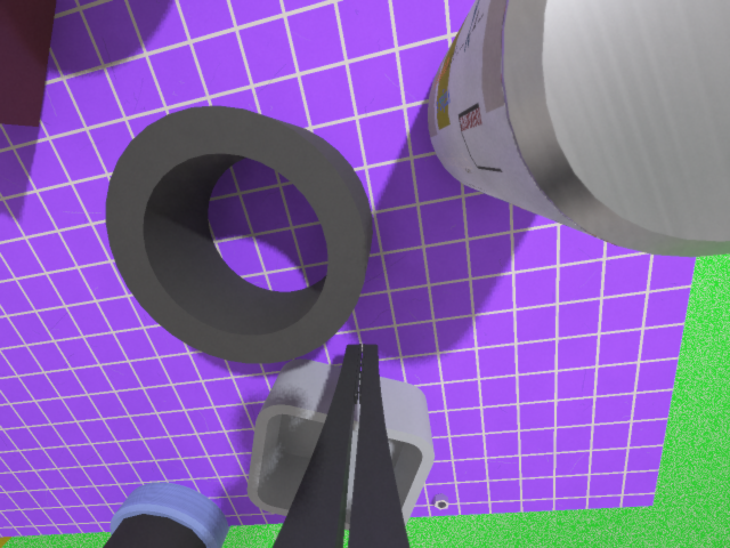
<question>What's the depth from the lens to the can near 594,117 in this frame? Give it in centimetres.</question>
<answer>4.6 centimetres.</answer>
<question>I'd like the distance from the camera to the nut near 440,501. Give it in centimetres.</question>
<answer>23 centimetres.</answer>
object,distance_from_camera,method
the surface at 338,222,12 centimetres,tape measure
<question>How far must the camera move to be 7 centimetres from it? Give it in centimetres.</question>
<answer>5 centimetres.</answer>
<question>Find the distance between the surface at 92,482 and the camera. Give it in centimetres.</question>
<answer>26.6 centimetres.</answer>
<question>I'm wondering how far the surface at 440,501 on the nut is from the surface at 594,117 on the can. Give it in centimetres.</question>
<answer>27.2 centimetres.</answer>
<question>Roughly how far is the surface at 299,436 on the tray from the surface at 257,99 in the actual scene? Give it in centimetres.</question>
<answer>21.5 centimetres.</answer>
